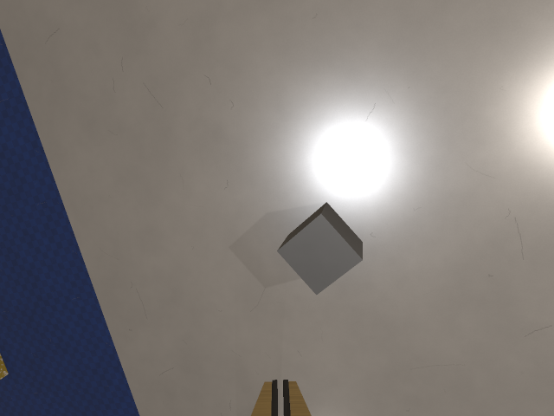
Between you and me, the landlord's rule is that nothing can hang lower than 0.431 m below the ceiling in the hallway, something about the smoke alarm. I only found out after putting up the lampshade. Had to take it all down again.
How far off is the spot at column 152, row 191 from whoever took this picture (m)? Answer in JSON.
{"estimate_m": 0.341}
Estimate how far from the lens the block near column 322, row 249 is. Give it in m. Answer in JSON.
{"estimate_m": 0.267}
